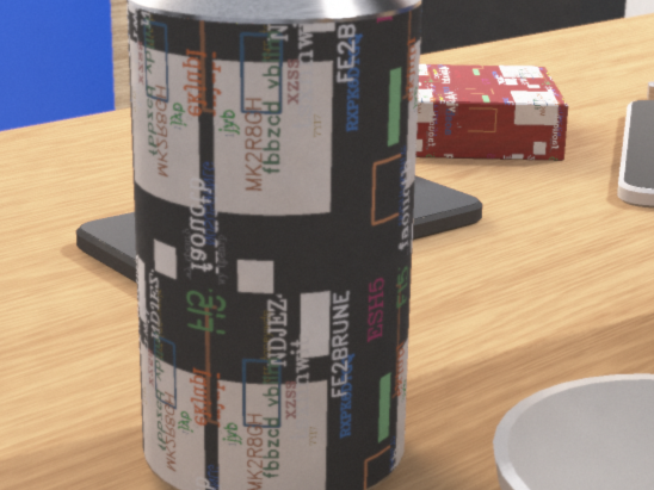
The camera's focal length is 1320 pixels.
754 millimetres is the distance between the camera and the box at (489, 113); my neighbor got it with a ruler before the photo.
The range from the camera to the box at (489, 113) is 754 millimetres.
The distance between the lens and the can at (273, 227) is 358 millimetres.
